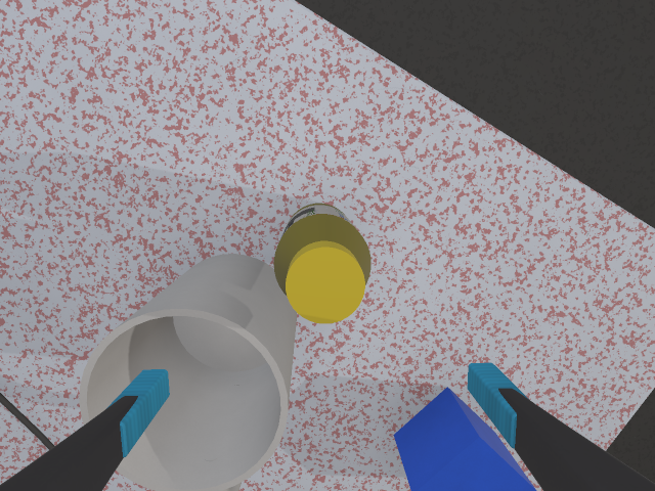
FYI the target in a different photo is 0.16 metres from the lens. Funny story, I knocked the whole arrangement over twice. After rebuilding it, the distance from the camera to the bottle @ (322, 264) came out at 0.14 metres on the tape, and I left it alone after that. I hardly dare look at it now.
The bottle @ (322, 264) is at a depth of 0.14 metres.
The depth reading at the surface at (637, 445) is 1.15 metres.
